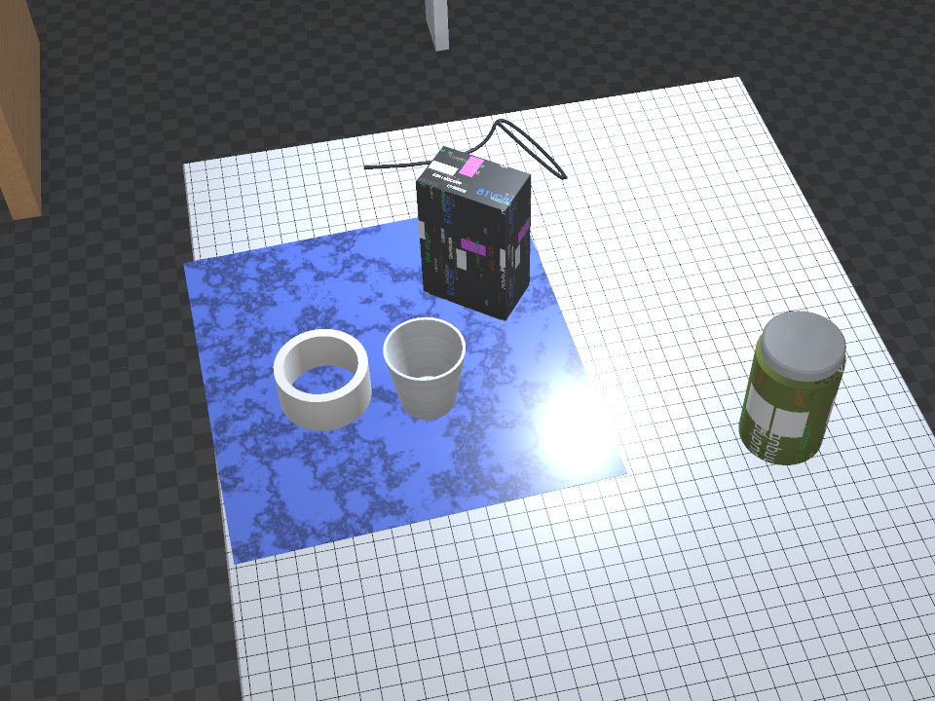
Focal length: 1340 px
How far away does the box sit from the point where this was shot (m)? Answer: 1.37 m
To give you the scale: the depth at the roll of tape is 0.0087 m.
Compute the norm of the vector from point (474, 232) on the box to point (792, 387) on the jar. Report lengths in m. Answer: 0.36 m
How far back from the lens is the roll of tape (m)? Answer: That 0.0087 m doesn't fit this picture. I'd estimate 1.4 m.
